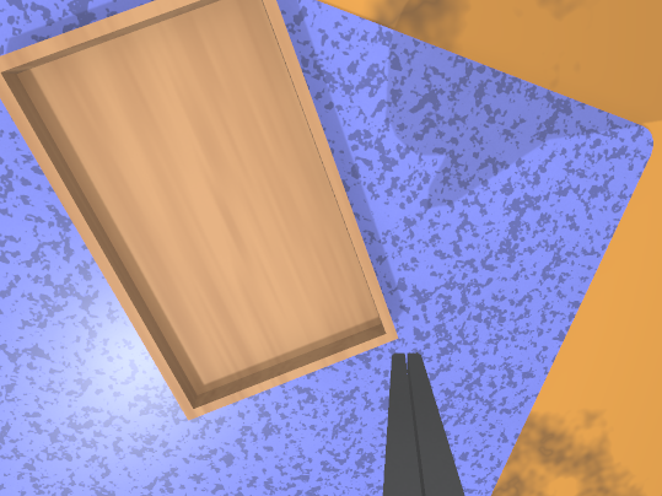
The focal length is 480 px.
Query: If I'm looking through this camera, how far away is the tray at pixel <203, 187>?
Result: About 0.164 meters
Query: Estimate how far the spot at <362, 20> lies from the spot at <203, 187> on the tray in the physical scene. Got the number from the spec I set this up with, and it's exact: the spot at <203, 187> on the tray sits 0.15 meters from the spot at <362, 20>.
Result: 0.15 meters
